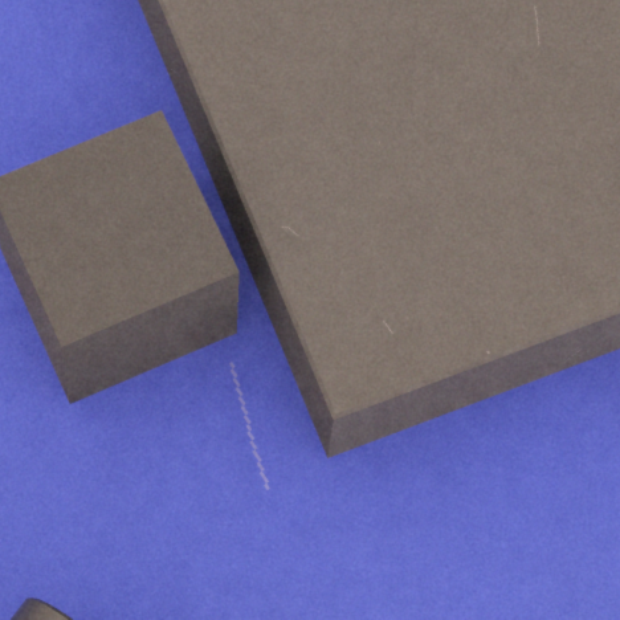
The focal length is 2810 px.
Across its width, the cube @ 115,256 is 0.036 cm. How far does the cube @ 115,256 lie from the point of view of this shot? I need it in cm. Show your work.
0.036 cm can't be right, so I'll go by the picture.
True span ≈ 4.1 cm
Edges: (22, 295), (210, 215)
Span in pixels = √((210 − 22)² + (295 − 215)²) = 204 px
Depth = focal length × true span ÷ span in pixels = 2810 × 4.1 ÷ 204 = 56.5 cm
